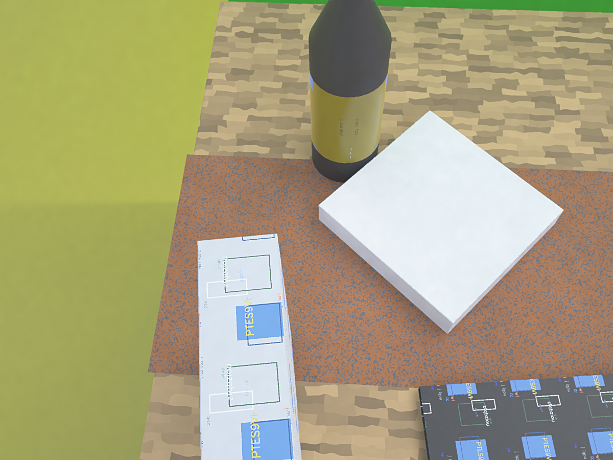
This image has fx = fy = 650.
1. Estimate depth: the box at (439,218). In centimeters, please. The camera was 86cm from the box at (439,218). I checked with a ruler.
86 centimetres from the camera.
